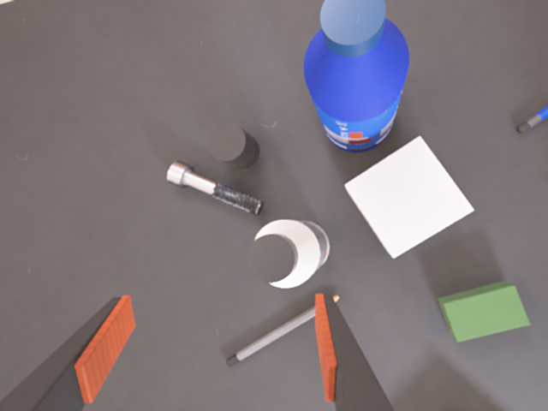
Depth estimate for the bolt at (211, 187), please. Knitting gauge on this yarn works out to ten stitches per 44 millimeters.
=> 357 millimeters.
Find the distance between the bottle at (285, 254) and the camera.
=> 225 millimeters.
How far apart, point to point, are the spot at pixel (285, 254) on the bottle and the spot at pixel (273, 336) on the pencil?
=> 155 millimeters.
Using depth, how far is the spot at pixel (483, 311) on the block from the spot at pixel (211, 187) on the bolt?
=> 254 millimeters.
